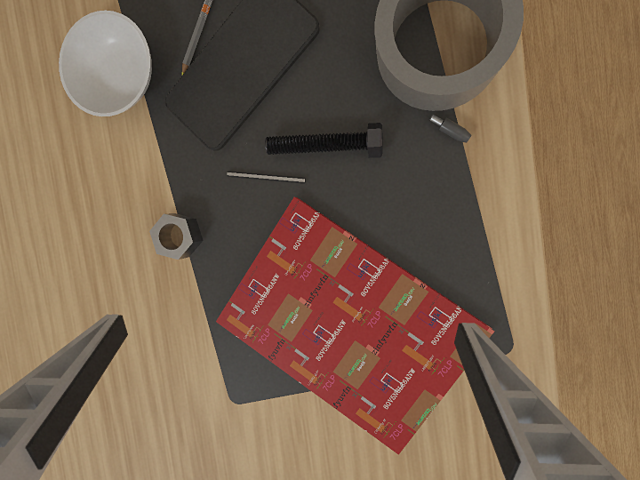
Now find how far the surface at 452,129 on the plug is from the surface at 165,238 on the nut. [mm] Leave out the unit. 275
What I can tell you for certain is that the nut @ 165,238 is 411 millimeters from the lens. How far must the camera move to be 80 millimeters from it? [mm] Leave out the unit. 331
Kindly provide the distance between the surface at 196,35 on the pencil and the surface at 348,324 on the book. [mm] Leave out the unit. 322
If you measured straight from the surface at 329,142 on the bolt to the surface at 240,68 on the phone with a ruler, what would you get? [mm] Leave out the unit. 117
